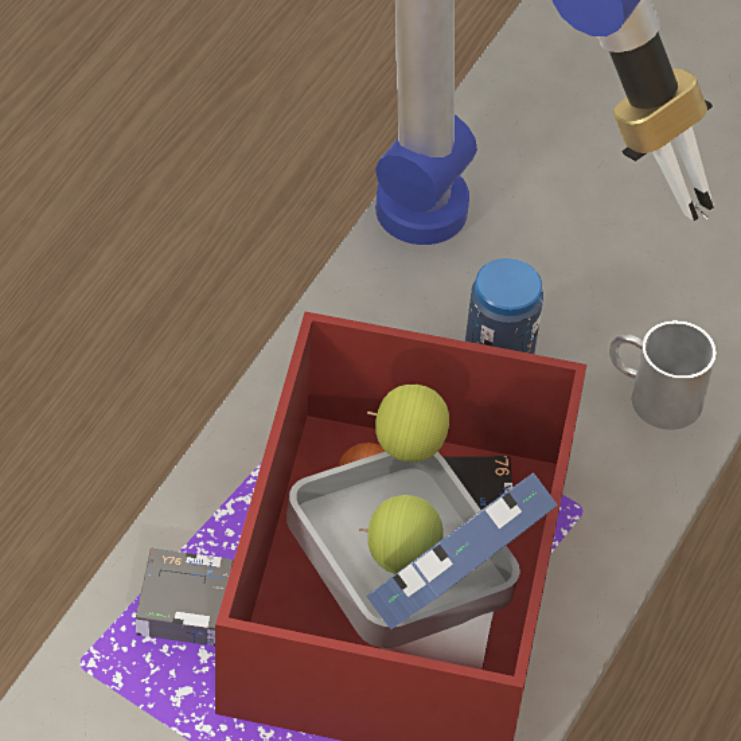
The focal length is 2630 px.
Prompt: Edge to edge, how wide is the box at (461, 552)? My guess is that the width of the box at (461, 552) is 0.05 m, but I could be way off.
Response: My estimate is 0.04 m.

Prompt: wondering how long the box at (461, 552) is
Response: It's 0.21 m long.

